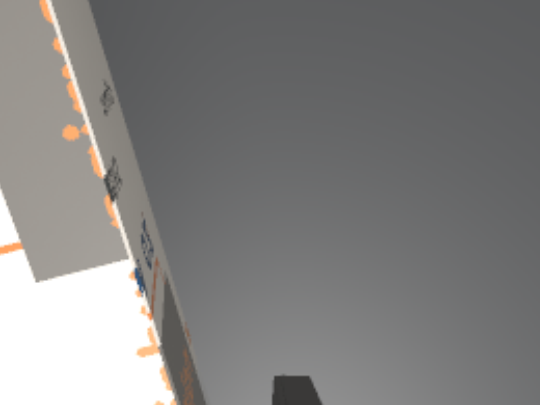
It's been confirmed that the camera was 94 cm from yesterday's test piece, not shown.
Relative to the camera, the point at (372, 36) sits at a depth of 22 cm.
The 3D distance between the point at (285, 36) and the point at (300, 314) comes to 9 cm.
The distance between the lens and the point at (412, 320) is 25 cm.
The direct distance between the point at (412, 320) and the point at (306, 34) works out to 10 cm.
